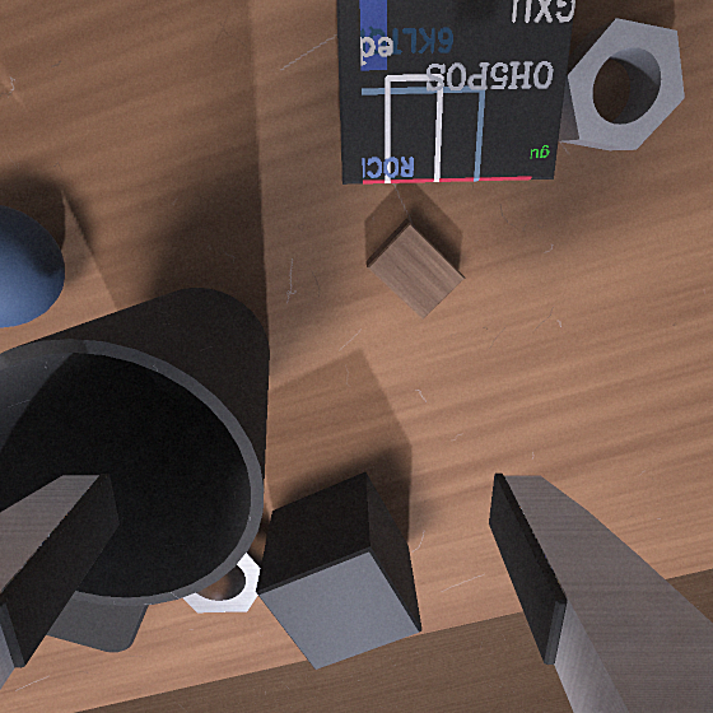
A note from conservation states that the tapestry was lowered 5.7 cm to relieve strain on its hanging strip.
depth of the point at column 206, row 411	20 cm.
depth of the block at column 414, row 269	17 cm.
